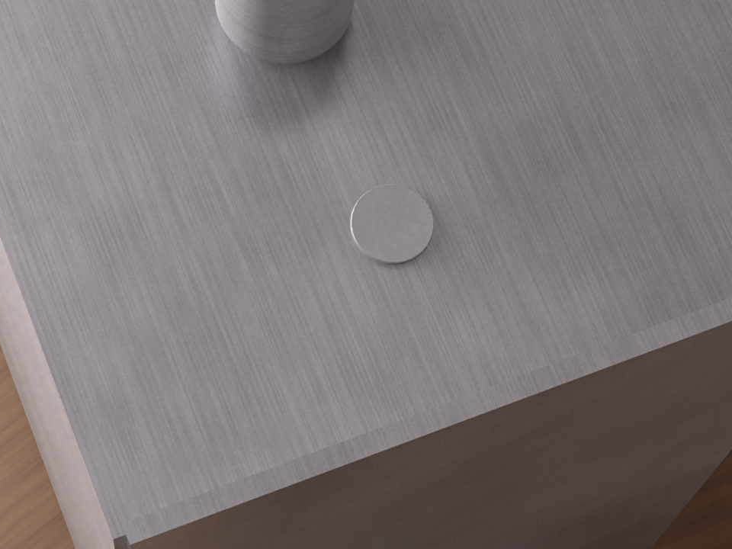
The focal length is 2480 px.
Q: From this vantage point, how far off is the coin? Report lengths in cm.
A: 65.7
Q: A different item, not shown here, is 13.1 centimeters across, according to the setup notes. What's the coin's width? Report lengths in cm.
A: 2.2
